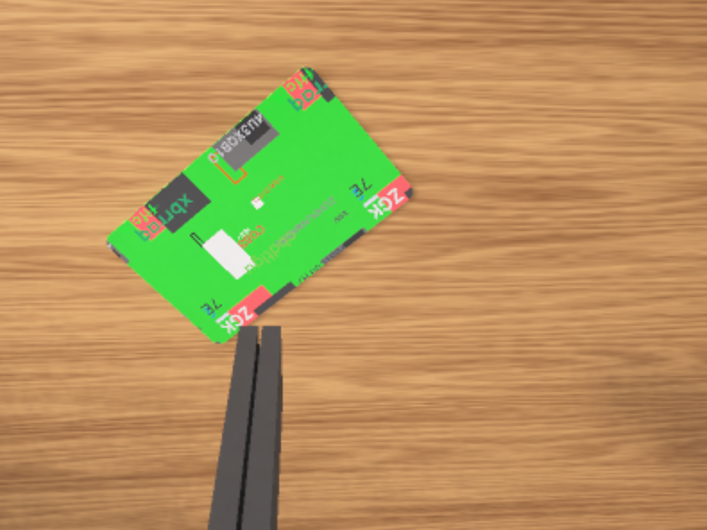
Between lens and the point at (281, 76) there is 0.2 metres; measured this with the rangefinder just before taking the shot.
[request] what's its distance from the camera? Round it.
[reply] The point at (281, 76) sits 0.2 metres from the camera.
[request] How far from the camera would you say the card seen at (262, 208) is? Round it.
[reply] The card seen at (262, 208) is at a depth of 0.22 metres.
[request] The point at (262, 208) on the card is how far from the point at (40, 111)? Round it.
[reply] The distance from the point at (262, 208) on the card to the point at (40, 111) is 0.07 metres.
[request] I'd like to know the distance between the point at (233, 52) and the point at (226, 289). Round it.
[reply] The straight-line distance between the point at (233, 52) and the point at (226, 289) is 0.08 metres.
